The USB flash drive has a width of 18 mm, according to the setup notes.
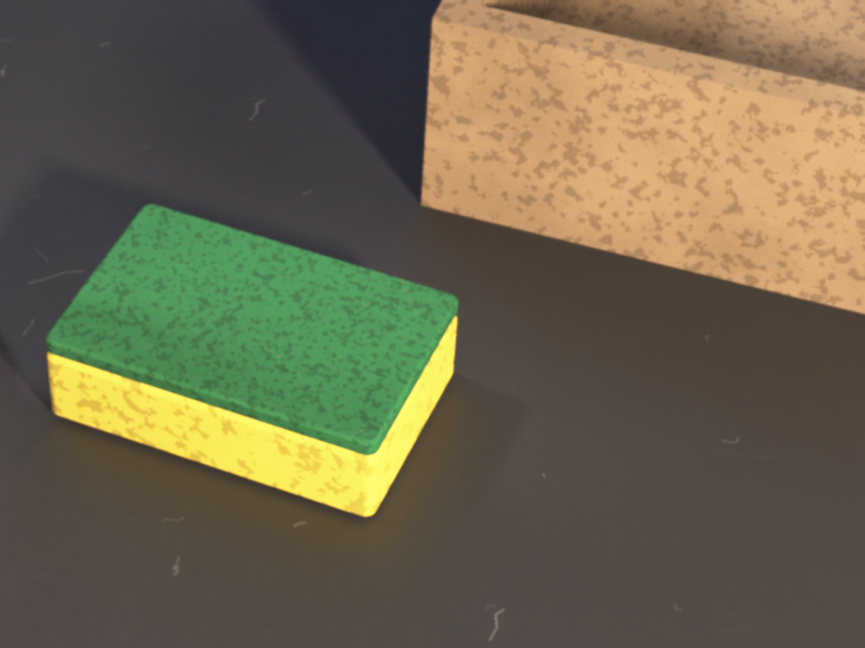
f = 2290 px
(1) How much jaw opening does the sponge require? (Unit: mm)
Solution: 73 mm.
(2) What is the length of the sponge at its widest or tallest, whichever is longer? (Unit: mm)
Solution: 109 mm.
